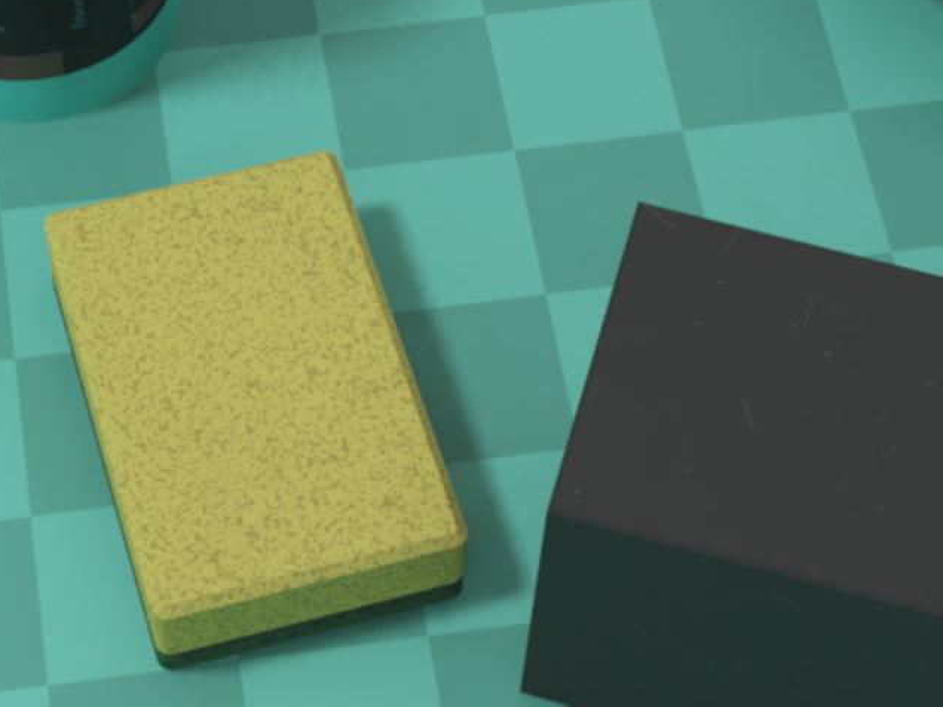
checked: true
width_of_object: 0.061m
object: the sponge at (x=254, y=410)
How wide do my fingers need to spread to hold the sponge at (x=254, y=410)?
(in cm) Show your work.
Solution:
Physical size ≈ 6.1 cm (as stated)
Answer: 6.1 cm
